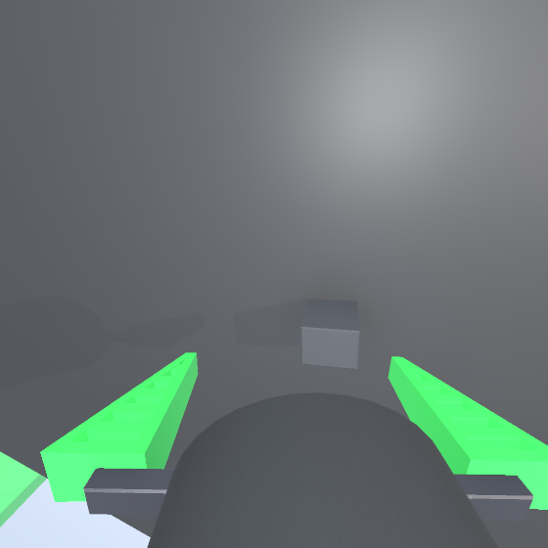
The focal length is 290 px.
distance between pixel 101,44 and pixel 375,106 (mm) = 187
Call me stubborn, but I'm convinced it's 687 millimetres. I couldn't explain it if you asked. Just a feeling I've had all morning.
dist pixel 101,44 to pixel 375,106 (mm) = 187
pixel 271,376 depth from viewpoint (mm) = 260
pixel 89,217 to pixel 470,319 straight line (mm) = 308
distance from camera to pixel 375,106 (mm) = 173
